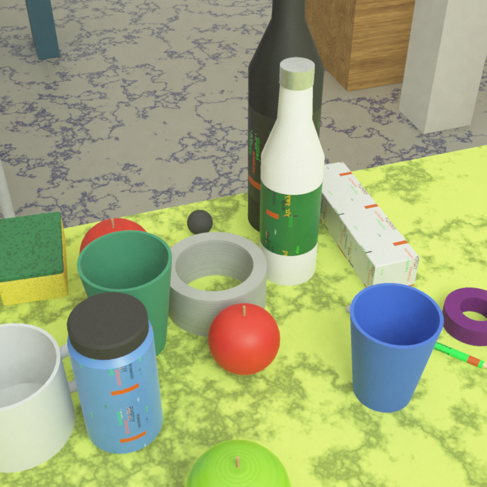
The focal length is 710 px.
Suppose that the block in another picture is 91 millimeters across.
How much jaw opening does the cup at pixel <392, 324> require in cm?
6.7

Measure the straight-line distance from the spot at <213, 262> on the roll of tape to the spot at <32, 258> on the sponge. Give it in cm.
18.1

